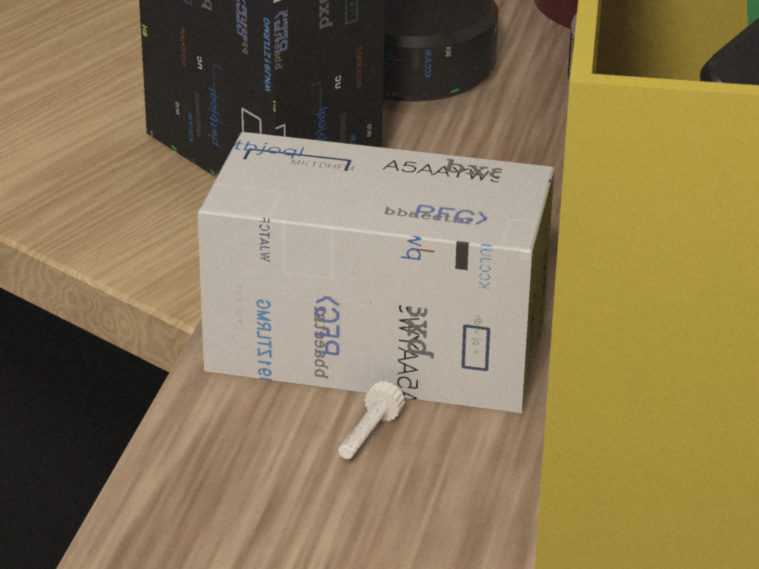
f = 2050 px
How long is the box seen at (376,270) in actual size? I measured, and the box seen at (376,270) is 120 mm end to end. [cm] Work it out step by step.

Real size = 12.0 cm (given)
No estimate is needed, so the answer is 12.0 cm.
